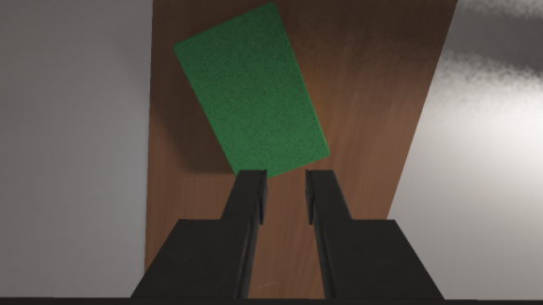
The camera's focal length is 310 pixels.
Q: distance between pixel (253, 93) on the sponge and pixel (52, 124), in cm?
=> 16.6 cm
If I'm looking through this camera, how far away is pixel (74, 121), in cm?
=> 24.9 cm
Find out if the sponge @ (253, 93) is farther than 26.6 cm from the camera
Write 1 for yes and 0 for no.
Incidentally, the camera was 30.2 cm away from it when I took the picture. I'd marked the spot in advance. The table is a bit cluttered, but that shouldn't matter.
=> 1
